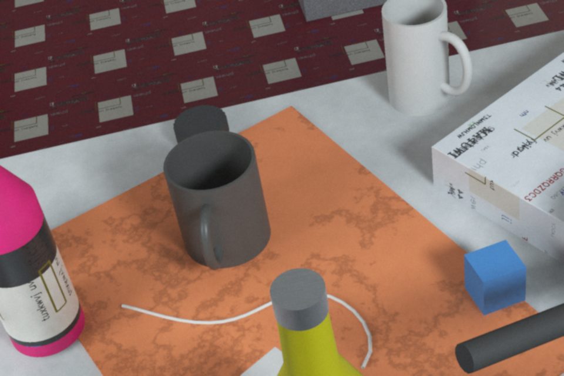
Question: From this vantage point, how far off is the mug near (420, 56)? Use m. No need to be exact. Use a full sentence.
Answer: The depth of the mug near (420, 56) is 1.07 m.

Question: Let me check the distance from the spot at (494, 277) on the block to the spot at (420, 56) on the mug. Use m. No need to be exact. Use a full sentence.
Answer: The straight-line distance between the spot at (494, 277) on the block and the spot at (420, 56) on the mug is 0.29 m.

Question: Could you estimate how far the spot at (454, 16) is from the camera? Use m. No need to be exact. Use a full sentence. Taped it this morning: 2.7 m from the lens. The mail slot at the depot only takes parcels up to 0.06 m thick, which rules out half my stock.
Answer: The distance from the camera to the spot at (454, 16) is 2.7 m.

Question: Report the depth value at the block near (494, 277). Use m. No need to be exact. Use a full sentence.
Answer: The camera sees the block near (494, 277) at a depth of 0.93 m.

